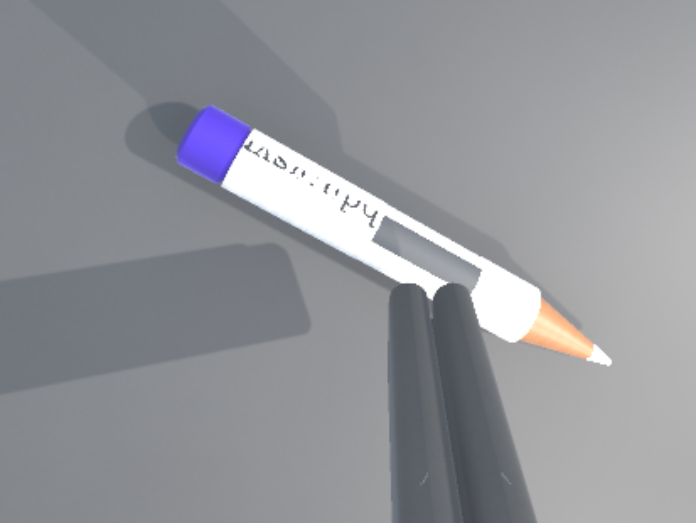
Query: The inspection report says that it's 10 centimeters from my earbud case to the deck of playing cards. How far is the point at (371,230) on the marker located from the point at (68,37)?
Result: 7 centimeters
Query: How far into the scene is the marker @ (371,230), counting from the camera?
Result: 12 centimeters
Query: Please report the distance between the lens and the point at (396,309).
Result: 10 centimeters
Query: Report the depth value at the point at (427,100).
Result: 13 centimeters
